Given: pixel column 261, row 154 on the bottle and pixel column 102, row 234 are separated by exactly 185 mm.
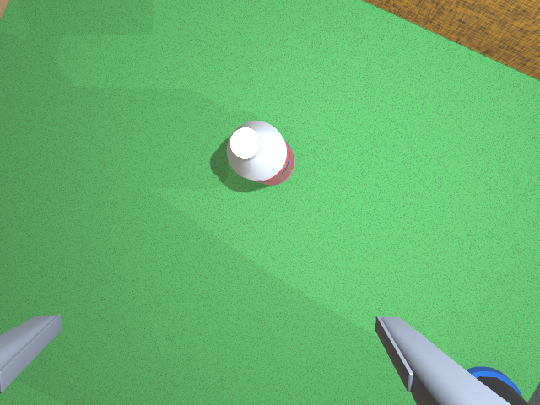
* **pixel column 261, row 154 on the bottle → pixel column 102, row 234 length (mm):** 185
